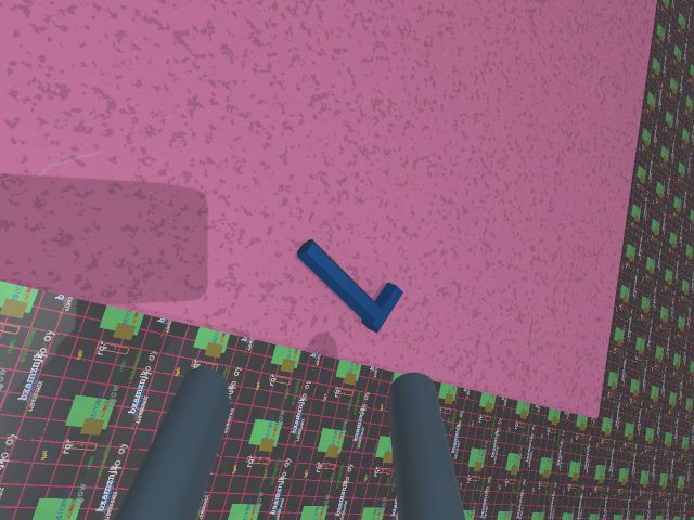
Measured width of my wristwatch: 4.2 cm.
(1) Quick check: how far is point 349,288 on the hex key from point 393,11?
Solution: Around 13.6 cm, point to point.
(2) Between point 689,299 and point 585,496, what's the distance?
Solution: They're about 108.1 cm apart.
